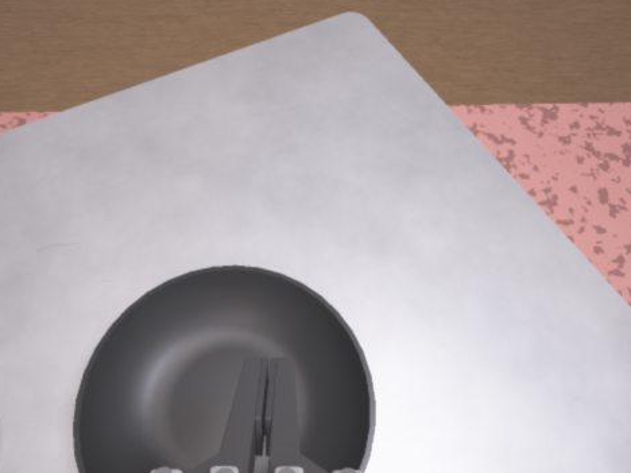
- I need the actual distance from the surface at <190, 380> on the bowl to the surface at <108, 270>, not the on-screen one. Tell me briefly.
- roughly 9.2 cm
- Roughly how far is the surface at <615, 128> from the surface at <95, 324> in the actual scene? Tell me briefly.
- Just about 41.5 cm.
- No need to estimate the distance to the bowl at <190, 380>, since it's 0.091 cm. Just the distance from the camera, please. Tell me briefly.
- About 26.3 cm, going by the photo. Is 0.091 cm a typo?
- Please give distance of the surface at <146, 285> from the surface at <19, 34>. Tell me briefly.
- They're about 174.3 cm apart.
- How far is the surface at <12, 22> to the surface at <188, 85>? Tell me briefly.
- Roughly 168.6 cm in a straight line.
